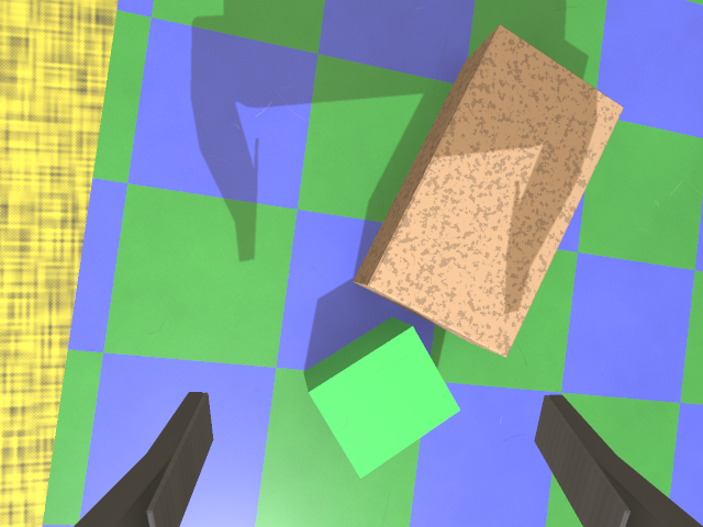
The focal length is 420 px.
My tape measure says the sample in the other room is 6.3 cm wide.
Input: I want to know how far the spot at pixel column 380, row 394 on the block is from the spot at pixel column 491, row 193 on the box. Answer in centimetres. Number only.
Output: 7.6
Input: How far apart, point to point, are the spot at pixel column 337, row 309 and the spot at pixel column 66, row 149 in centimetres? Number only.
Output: 11.1
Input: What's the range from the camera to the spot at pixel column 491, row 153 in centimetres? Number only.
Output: 14.1
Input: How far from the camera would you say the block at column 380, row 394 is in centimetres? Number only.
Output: 13.8
